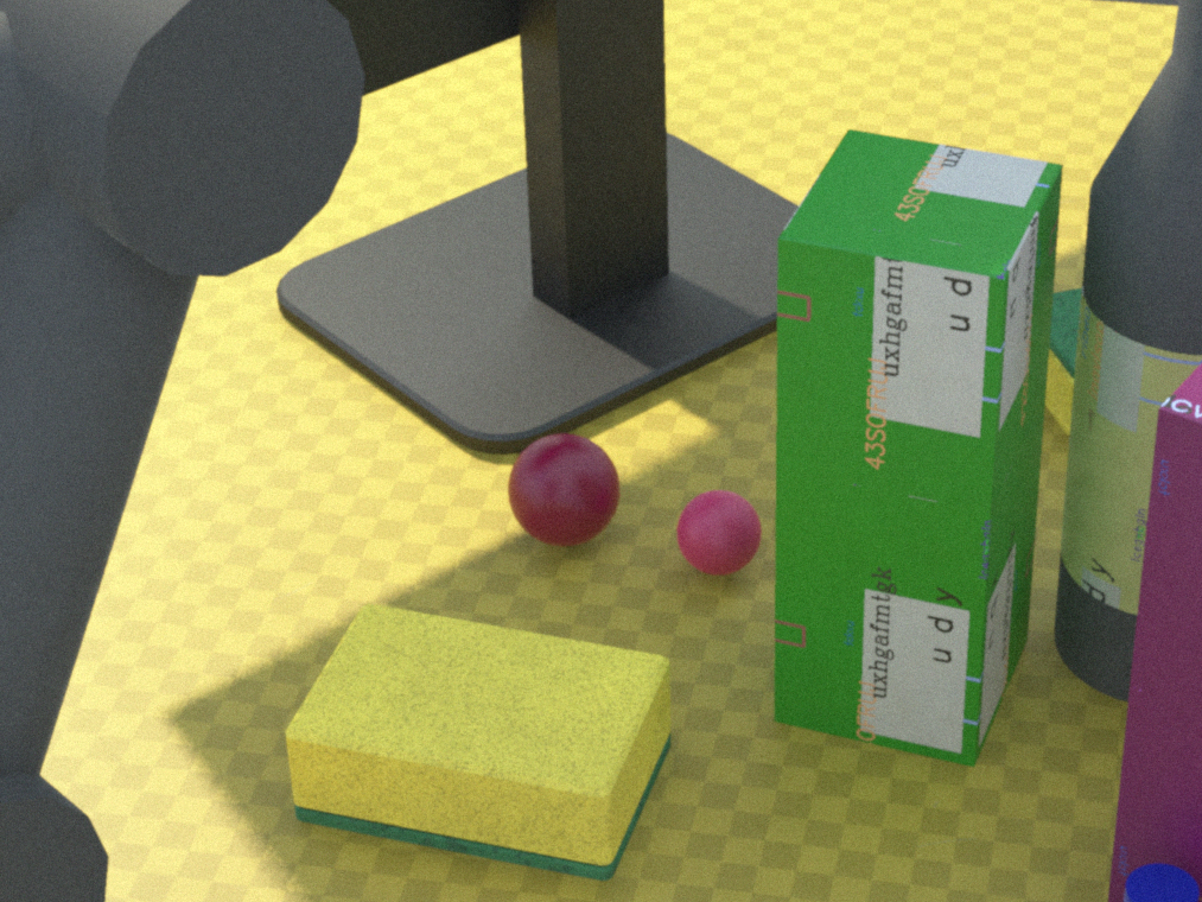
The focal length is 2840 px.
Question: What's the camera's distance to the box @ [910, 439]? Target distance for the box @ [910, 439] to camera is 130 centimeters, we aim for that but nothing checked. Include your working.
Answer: Actual span ≈ 21.2 cm
Opposite edges: (879, 745), (925, 141)
Apparent span = √((925 - 879)² + (745 - 141)²) = 606 px
Distance = focal length × actual span / apparent span = 2840 × 21.2 / 606 = 99.4 cm
